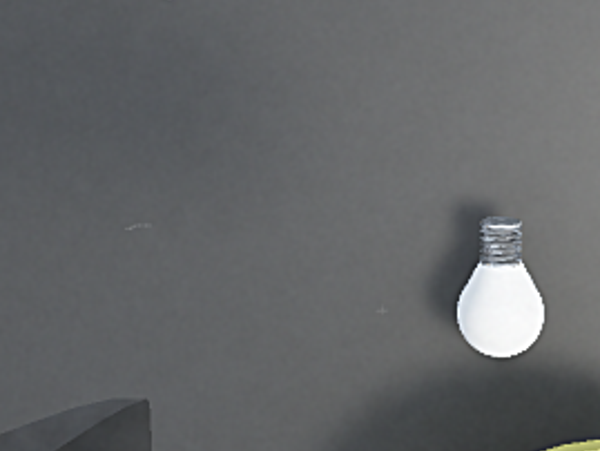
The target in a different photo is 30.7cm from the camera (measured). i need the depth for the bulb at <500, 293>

29.5cm.

